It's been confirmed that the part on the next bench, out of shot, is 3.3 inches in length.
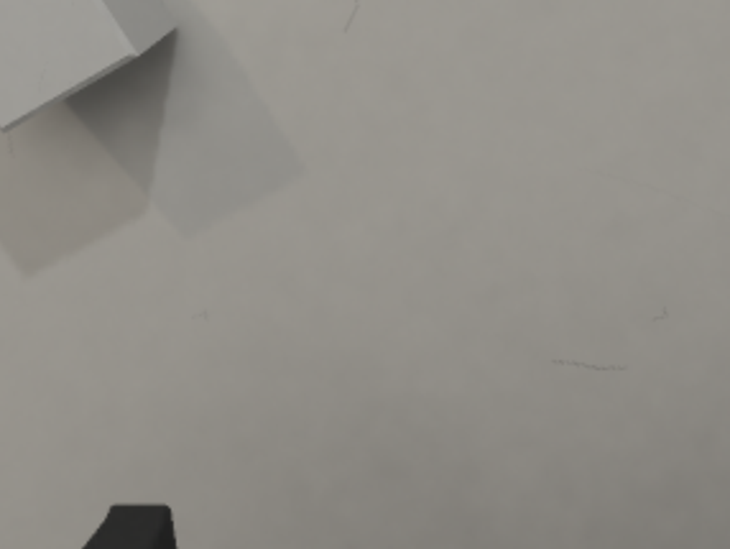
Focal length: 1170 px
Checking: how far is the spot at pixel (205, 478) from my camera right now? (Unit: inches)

9.4 inches.

